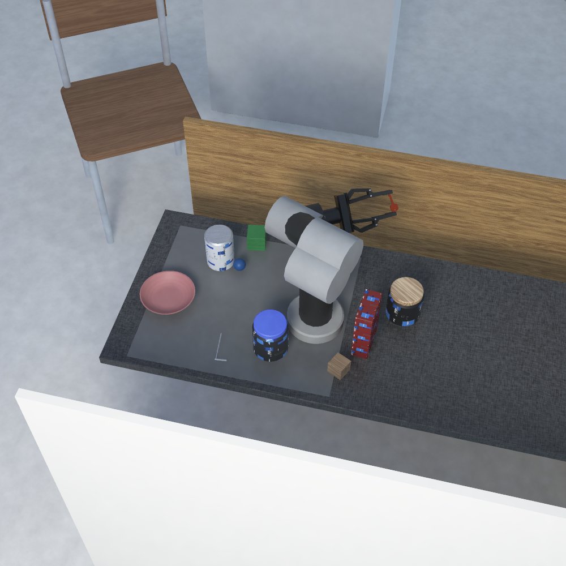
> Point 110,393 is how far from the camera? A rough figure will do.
2.9 metres
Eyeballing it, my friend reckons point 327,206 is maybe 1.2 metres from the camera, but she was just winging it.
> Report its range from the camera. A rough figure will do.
2.6 metres
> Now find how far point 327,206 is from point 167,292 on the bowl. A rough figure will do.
0.6 metres
